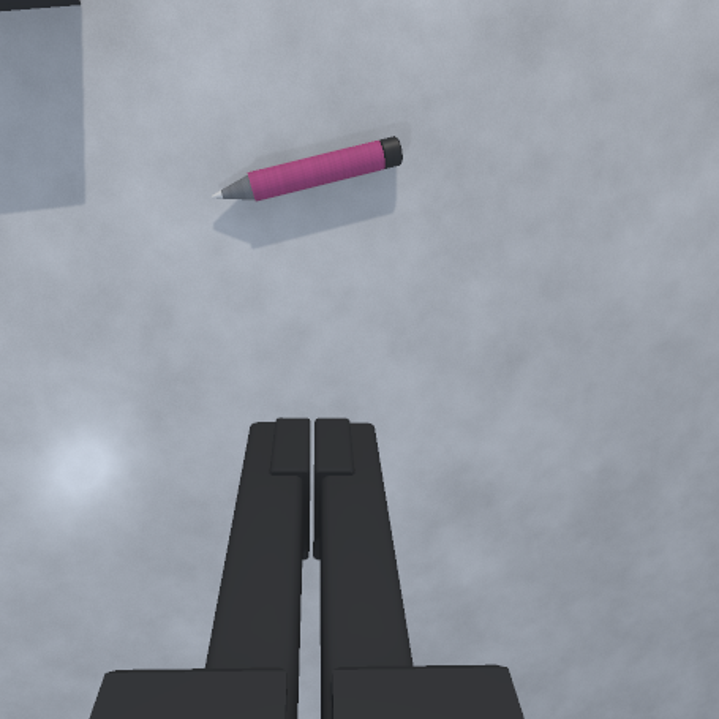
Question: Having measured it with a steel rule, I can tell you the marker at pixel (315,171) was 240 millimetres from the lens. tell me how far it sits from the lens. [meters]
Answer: The distance from the camera to the marker at pixel (315,171) is 0.24m.

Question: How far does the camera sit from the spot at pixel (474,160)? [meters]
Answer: In camera coordinates, the spot at pixel (474,160) has a depth of 0.265m.

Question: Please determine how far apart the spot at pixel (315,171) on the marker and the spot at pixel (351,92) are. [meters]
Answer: The straight-line distance between the spot at pixel (315,171) on the marker and the spot at pixel (351,92) is 0.041m.

